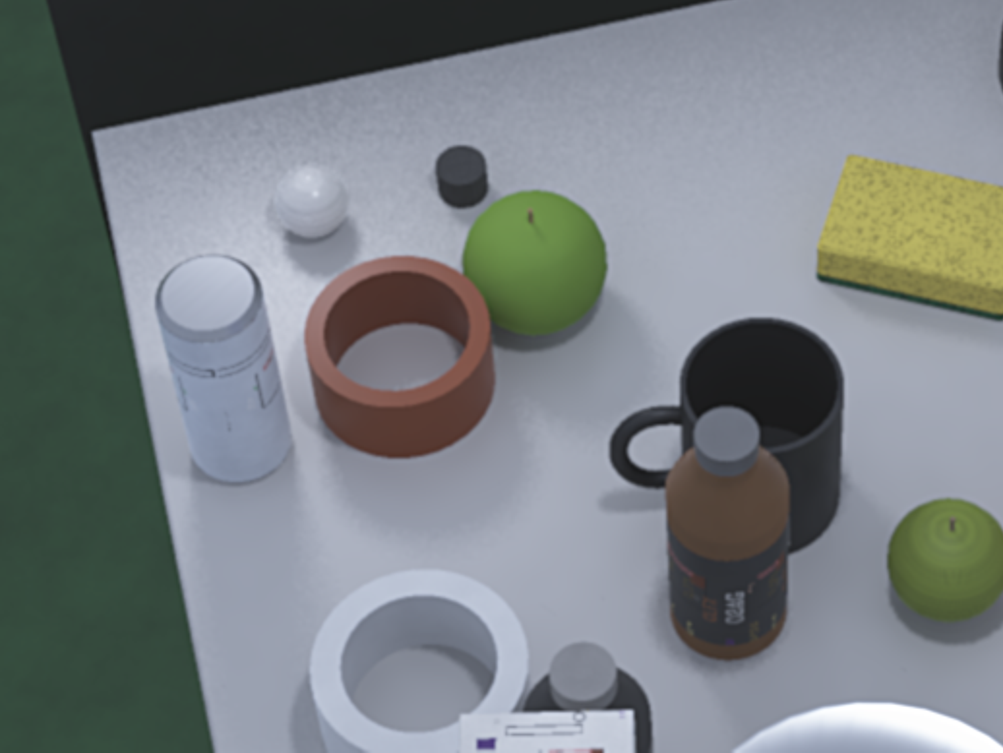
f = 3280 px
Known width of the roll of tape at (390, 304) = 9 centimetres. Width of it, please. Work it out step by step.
Physical size ≈ 9.0 cm (as stated)
No estimate is needed, so the answer is 9.0 cm.
